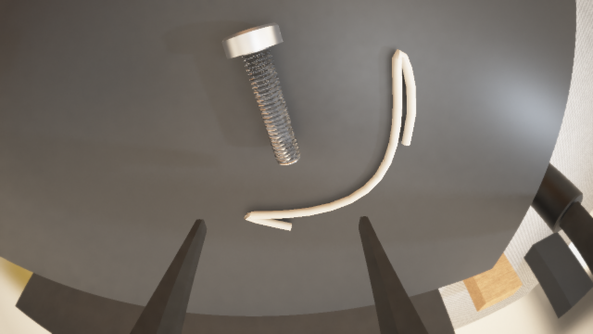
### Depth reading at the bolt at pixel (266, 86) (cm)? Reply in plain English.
Roughly 12 cm from the viewpoint.

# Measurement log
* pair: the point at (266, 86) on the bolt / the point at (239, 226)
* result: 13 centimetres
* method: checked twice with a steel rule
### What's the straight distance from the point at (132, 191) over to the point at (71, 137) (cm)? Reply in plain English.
I get 8 cm.

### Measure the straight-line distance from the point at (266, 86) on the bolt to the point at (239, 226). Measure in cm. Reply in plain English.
13 cm

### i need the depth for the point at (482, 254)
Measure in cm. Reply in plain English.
That's 25.7 cm.

